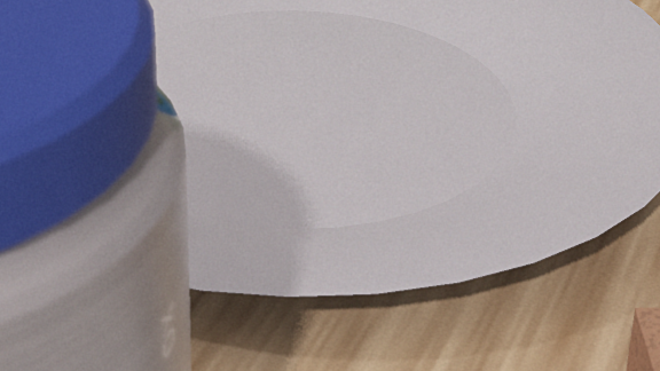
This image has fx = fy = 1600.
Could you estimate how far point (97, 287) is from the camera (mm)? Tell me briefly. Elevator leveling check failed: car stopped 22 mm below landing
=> The camera sees point (97, 287) at a depth of 188 mm.
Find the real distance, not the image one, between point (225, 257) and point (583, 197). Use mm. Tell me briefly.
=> Taking depth into account, point (225, 257) and point (583, 197) are 80 mm apart.
